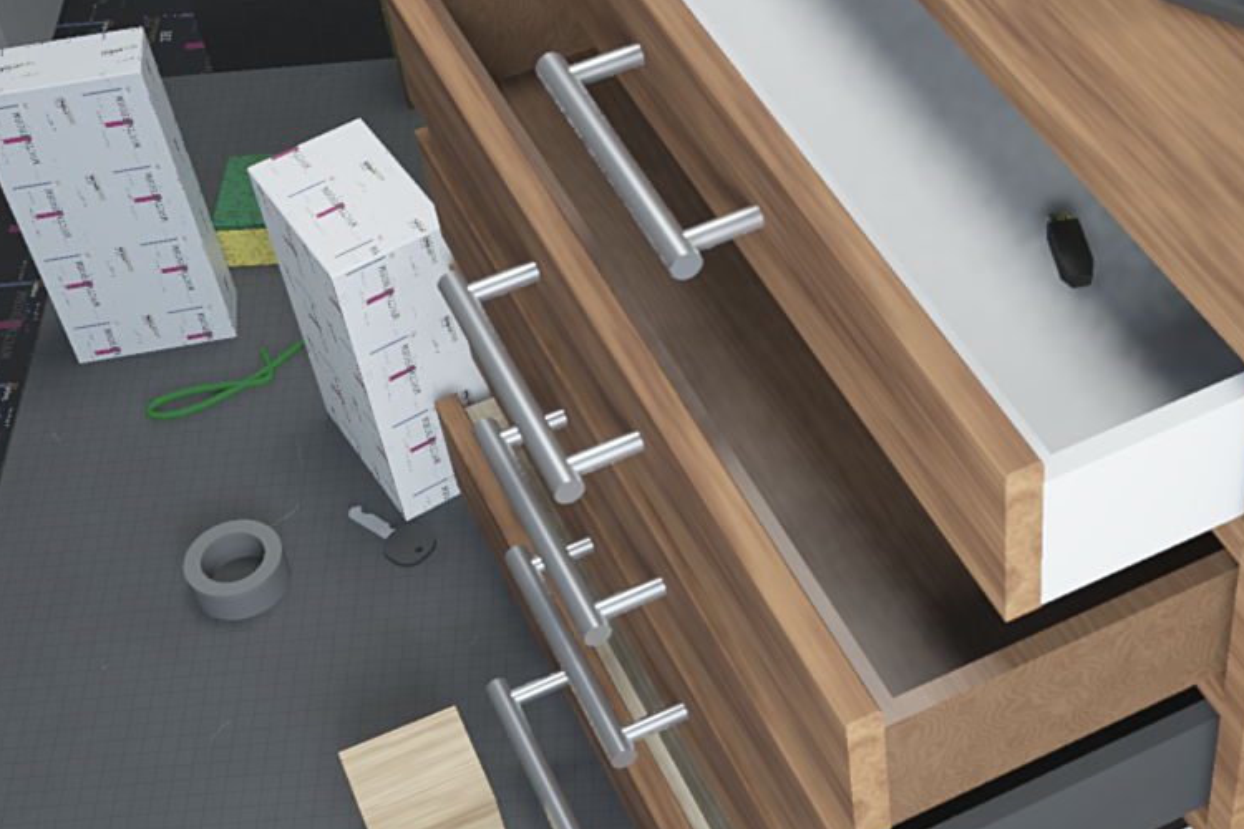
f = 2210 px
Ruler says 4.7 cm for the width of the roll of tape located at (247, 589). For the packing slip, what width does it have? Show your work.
Real span = 4.7 cm, as given
There's nothing to calculate: the width is 4.7 cm.
